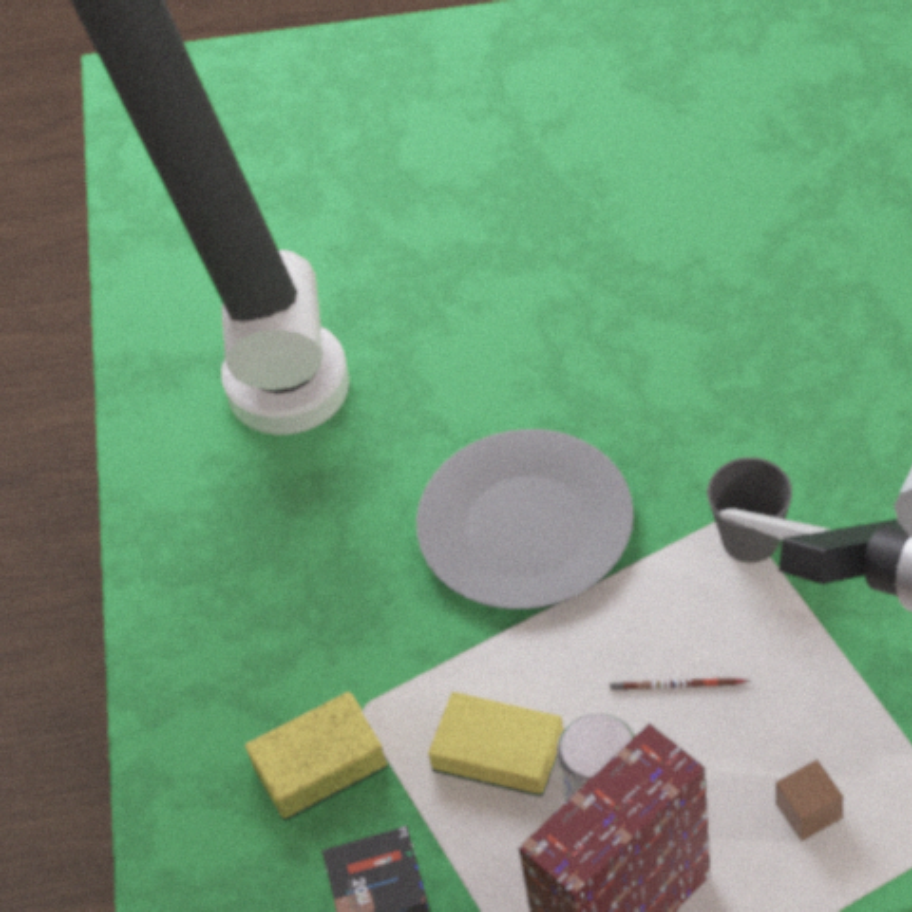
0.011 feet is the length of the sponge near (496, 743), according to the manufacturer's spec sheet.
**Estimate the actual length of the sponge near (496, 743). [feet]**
About 0.3 feet, going by the photo. Is 0.011 feet a typo?

